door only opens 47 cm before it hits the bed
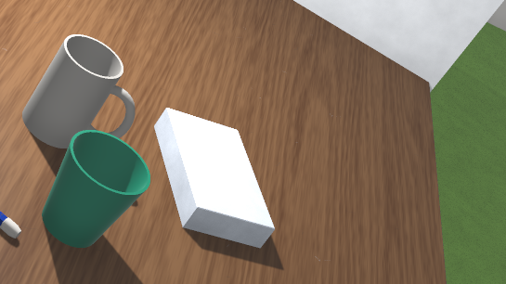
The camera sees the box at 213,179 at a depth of 117.8 cm.
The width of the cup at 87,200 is 7.1 cm.
